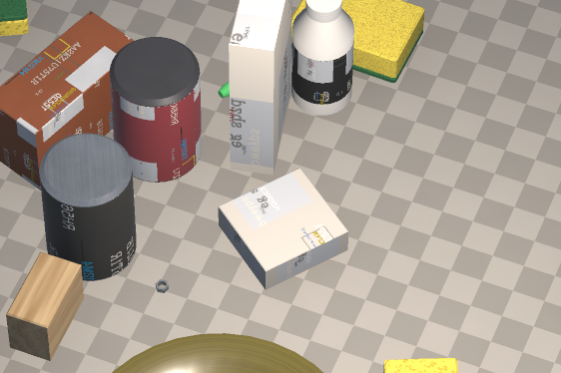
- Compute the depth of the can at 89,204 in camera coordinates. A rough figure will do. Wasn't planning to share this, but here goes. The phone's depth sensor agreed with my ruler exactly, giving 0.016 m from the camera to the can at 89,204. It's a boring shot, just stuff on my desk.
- Roughly 2.3 m. The 0.016 m figure must have the wrong number or unit.
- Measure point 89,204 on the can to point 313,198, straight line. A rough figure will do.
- That's roughly 0.2 m.
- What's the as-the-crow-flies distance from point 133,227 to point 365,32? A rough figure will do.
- It's about 0.3 m.
